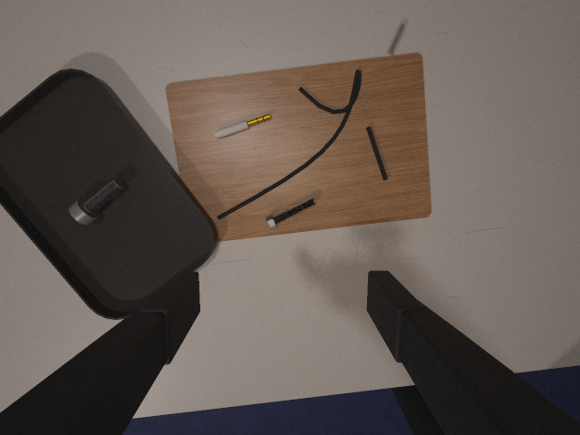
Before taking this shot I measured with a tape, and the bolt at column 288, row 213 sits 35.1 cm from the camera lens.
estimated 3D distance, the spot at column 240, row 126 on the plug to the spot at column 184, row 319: 26.7 cm
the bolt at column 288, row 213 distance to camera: 35.1 cm
